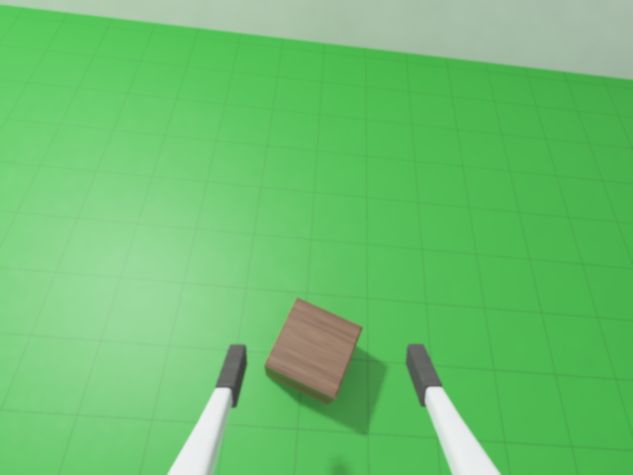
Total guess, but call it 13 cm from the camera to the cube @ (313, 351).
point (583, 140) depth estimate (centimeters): 35
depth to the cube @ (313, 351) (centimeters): 20
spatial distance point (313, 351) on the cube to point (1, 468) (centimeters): 17
